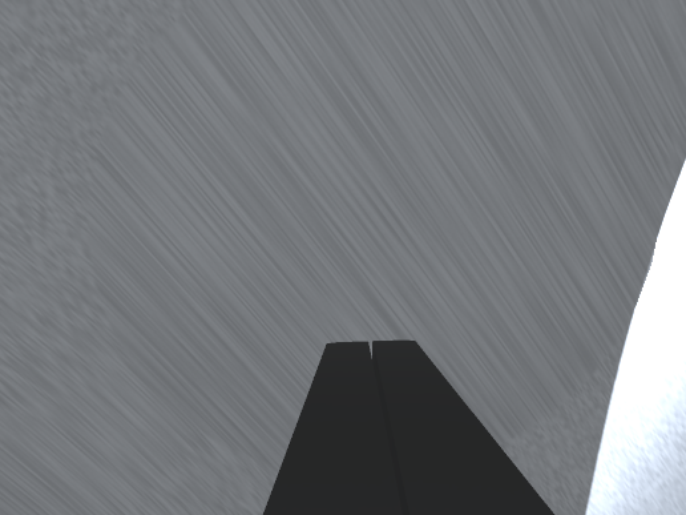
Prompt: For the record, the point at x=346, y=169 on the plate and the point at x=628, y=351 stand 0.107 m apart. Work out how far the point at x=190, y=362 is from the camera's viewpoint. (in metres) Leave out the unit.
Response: 0.197

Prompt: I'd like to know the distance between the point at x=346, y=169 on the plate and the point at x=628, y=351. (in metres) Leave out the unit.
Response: 0.107

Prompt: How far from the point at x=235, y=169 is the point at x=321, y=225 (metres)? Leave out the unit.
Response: 0.028

